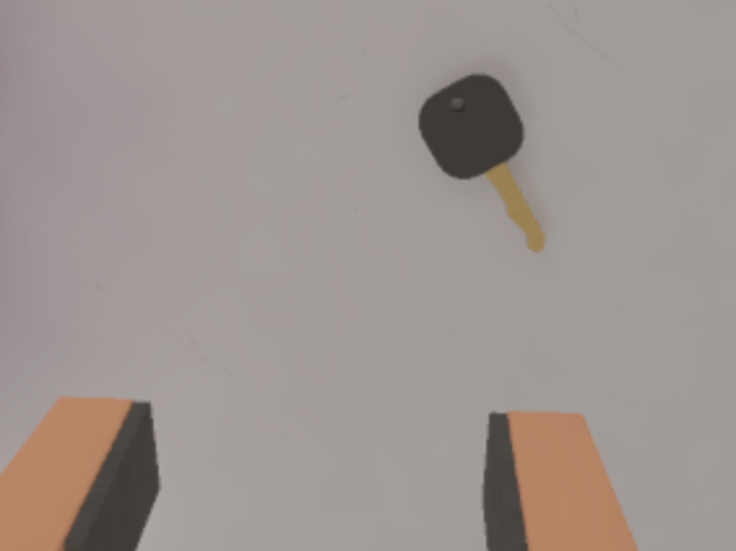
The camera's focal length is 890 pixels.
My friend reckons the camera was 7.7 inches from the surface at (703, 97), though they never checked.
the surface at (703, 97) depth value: 9.6 inches
